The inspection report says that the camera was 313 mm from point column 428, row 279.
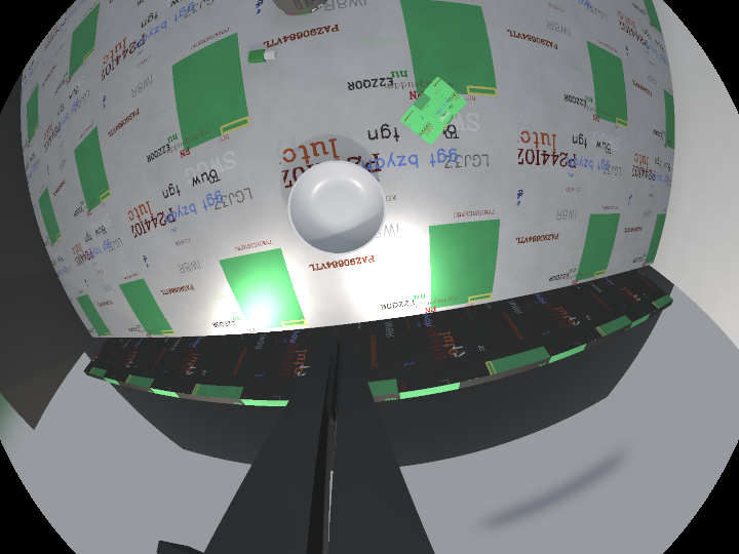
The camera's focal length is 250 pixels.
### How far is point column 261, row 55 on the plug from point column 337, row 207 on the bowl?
189 mm

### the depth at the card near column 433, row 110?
211 mm

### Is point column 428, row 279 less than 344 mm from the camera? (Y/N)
Y

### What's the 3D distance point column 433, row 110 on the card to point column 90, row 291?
707 mm

